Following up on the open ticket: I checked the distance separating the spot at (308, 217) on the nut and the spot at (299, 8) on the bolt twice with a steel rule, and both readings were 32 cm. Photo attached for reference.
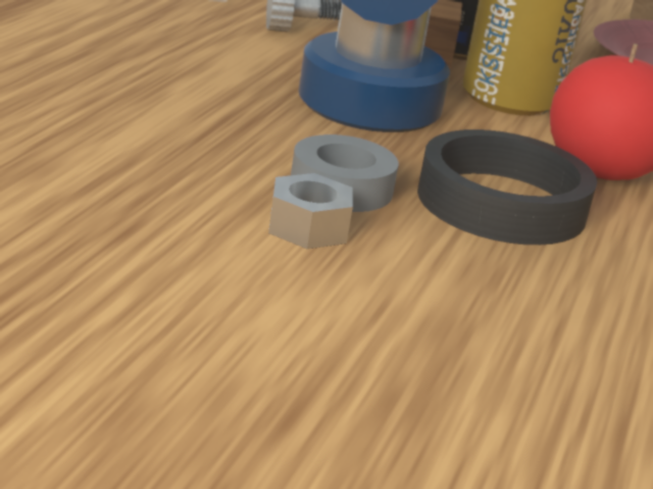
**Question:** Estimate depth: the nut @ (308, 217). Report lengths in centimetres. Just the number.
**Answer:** 55.3

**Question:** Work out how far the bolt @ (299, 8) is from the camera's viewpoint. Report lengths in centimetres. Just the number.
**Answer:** 83.3

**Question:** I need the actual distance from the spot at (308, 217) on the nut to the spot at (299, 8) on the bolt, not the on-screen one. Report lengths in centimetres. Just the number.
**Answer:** 32

